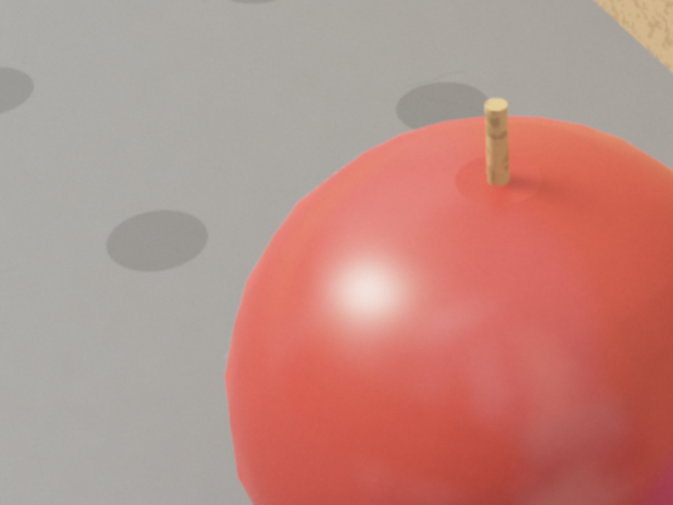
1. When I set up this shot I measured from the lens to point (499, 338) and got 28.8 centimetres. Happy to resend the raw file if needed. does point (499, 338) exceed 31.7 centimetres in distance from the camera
no
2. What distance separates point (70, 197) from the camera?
approx. 45.7 centimetres
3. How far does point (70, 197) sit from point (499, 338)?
approx. 19 centimetres
